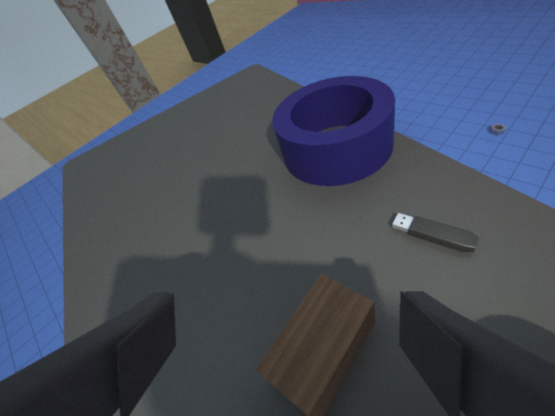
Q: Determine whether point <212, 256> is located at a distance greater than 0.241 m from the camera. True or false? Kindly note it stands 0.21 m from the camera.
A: false
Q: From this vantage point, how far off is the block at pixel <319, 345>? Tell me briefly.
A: Relative to the camera, the block at pixel <319, 345> sits at a depth of 0.129 m.
